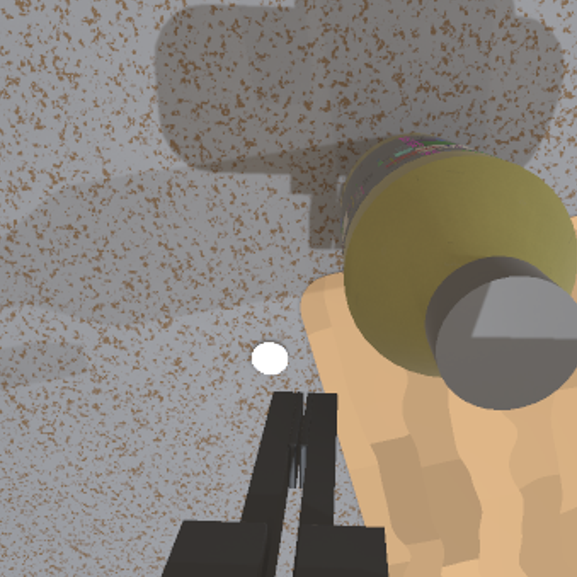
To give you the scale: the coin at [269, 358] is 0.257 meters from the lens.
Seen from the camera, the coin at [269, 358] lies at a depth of 0.257 meters.
